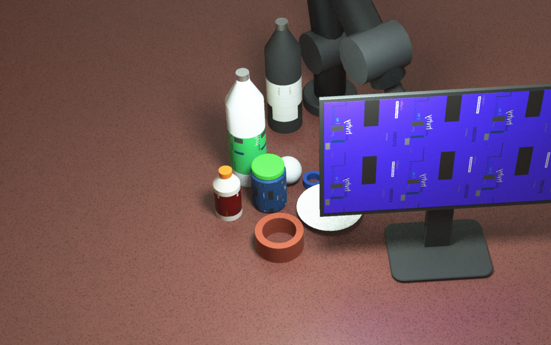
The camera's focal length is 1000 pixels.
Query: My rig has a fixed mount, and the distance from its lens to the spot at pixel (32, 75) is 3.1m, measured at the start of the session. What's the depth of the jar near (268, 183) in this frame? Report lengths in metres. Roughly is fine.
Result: Approx. 2.6m
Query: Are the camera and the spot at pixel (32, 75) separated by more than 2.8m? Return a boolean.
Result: True
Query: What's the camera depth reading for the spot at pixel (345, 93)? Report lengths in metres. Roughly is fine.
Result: Approx. 2.9m
